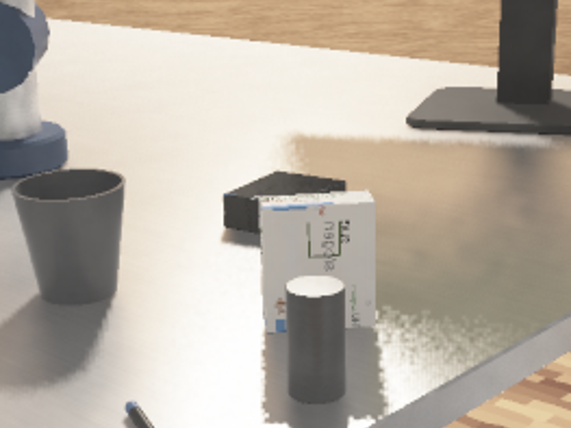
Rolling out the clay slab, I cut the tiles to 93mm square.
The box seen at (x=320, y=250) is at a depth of 783mm.
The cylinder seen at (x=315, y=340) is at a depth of 684mm.
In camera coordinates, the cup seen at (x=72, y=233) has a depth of 829mm.
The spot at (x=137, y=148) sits 1275mm from the camera.
